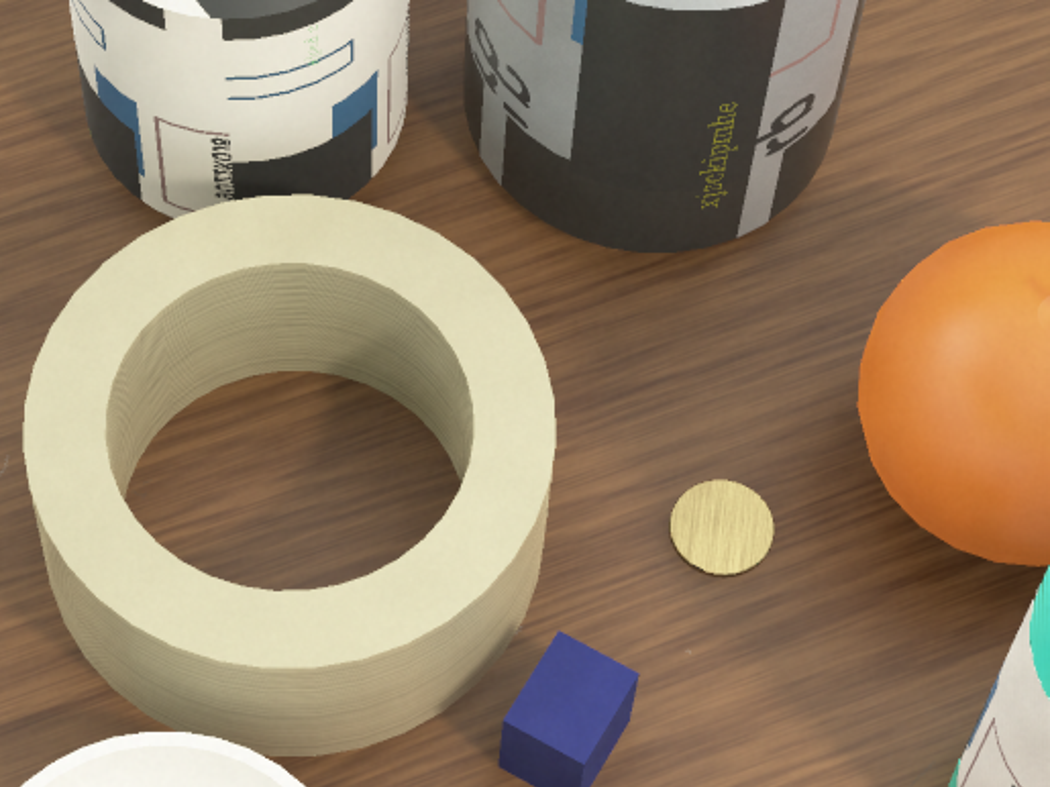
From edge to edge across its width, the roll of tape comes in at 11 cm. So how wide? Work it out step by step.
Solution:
Physical size = 11.0 cm (your figure)
Answer: 11.0 cm
